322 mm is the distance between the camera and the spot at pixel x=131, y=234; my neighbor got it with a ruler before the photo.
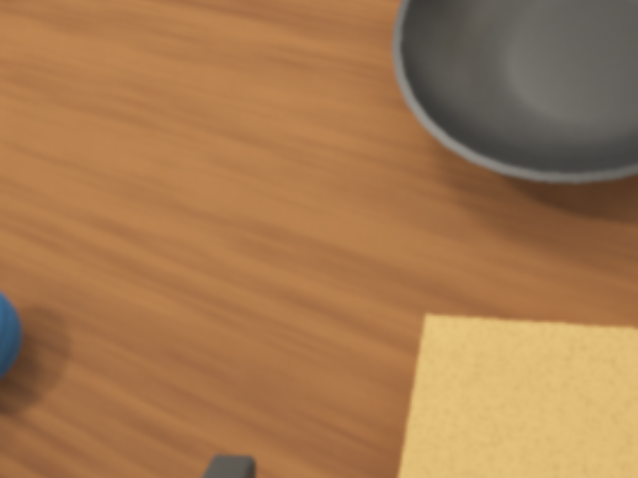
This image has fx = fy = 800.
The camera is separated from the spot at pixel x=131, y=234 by 322 mm.
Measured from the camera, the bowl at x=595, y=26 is 284 mm away.
